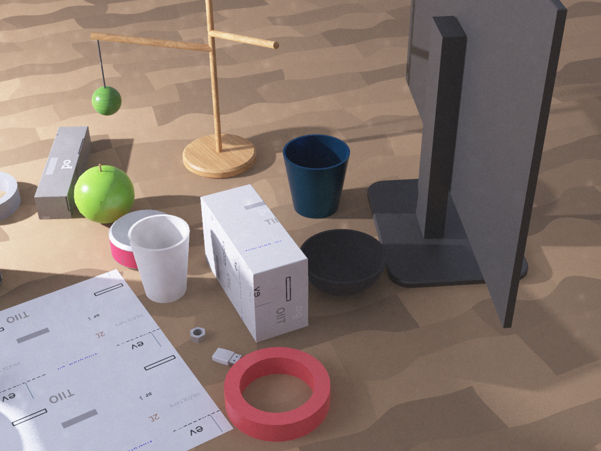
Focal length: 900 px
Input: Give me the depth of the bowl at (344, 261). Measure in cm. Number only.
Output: 109.2
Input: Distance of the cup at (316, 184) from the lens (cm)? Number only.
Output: 113.3
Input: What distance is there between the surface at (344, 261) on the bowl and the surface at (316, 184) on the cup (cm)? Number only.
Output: 11
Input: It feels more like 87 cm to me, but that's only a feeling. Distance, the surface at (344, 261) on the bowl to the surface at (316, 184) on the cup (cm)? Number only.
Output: 11
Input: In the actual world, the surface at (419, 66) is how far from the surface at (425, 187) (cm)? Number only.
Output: 20.7
